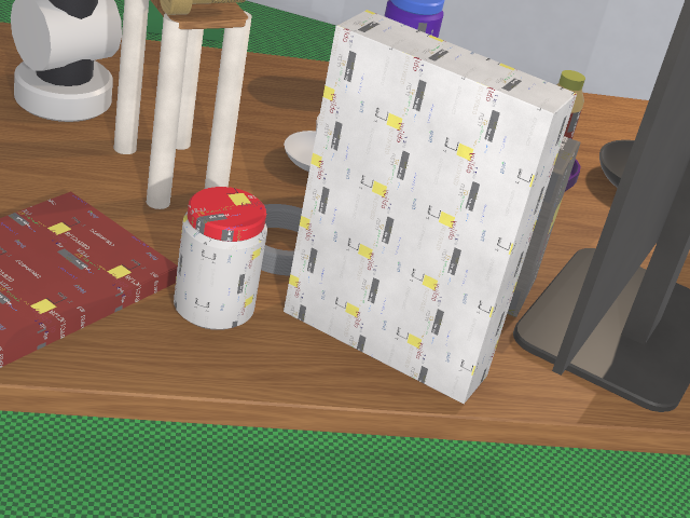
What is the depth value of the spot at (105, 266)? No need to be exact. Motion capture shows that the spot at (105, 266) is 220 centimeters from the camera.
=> Based on your figure, 220 centimeters.
